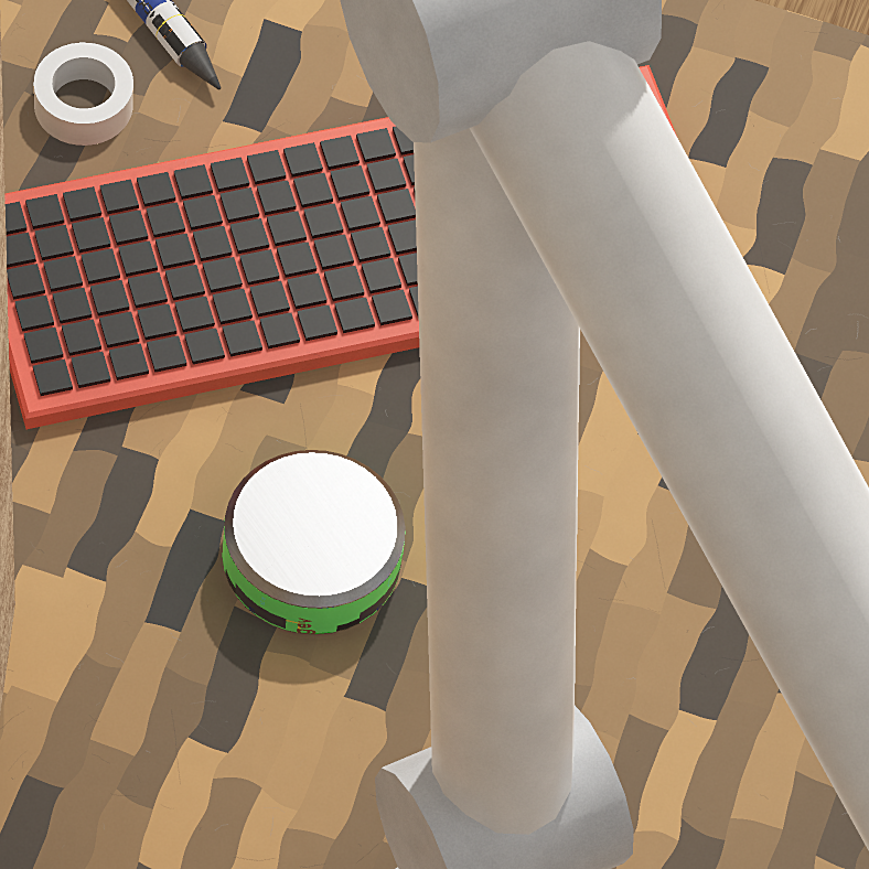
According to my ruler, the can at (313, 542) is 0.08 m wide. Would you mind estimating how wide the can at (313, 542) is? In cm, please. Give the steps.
Real span ≈ 8.0 cm (your figure)
Answer: 8.0 cm
